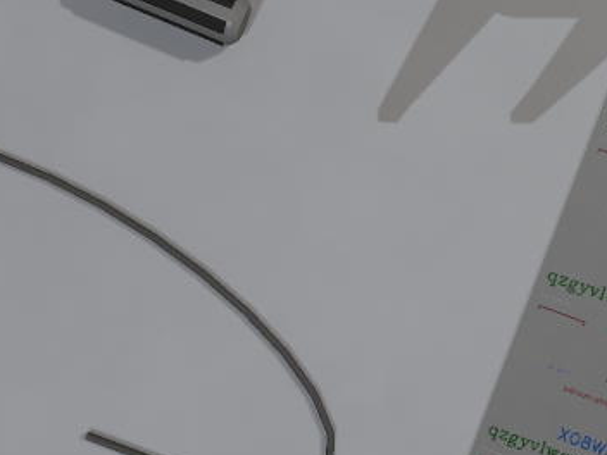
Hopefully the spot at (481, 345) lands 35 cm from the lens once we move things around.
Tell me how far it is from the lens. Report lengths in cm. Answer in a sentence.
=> Relative to the camera, the spot at (481, 345) sits at a depth of 28 cm.
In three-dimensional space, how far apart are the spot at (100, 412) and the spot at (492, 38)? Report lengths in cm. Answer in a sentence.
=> In the real scene, the spot at (100, 412) and the spot at (492, 38) are separated by 23.2 cm, point to point.
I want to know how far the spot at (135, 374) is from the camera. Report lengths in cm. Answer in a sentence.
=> In camera coordinates, the spot at (135, 374) has a depth of 27.8 cm.
